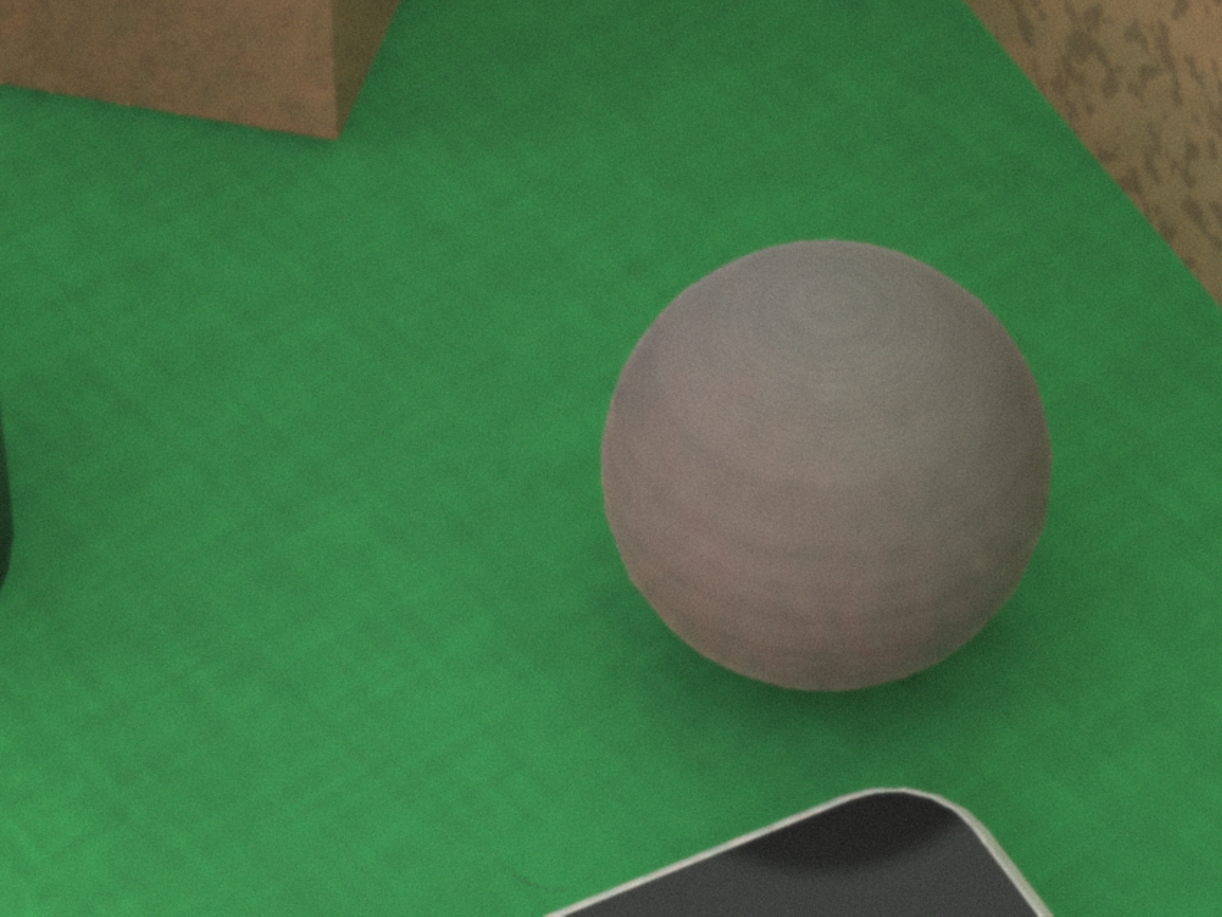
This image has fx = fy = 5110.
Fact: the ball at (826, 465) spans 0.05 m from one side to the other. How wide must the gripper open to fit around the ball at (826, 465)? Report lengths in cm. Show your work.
Real size ≈ 5.0 cm (from the question)
There's nothing to calculate: the width is 5.0 cm.
